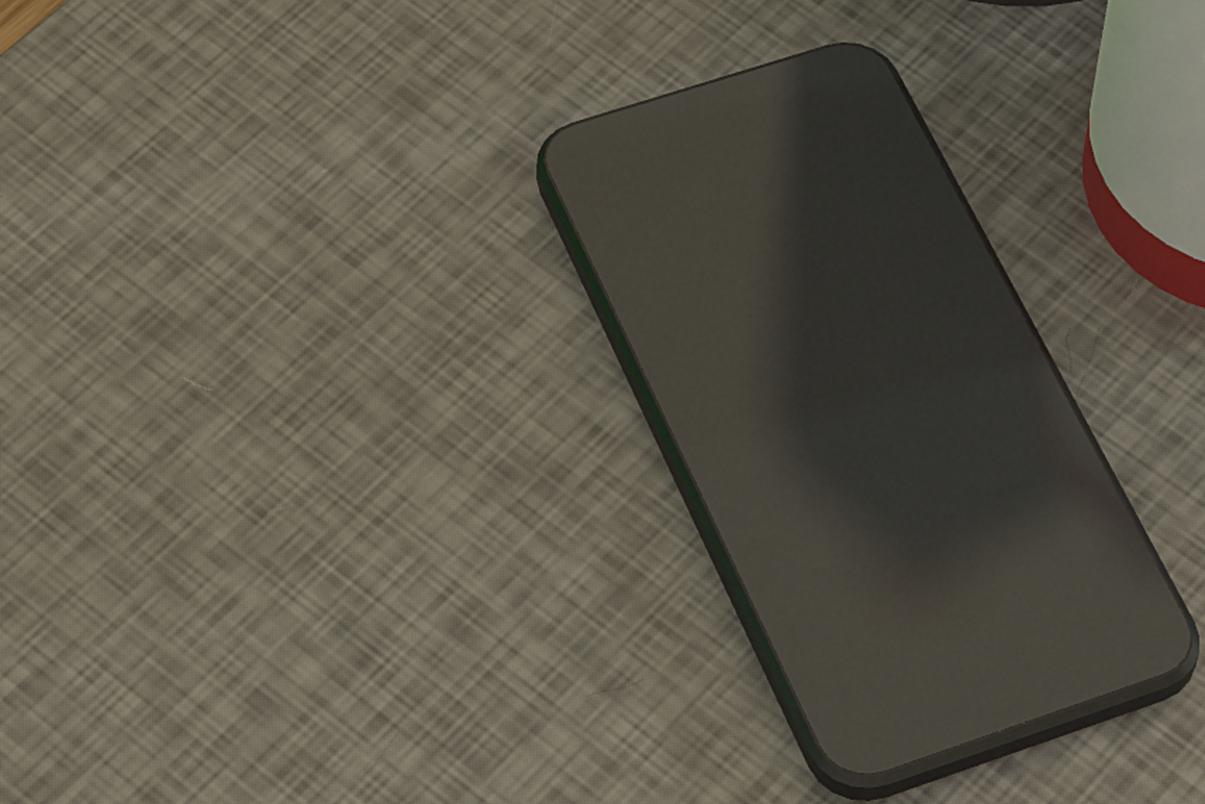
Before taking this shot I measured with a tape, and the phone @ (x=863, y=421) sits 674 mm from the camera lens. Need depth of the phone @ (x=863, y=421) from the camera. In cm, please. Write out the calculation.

Distance from the camera ≈ 67.4 cm, as given
No estimate is needed, so the answer is 67.4 cm.
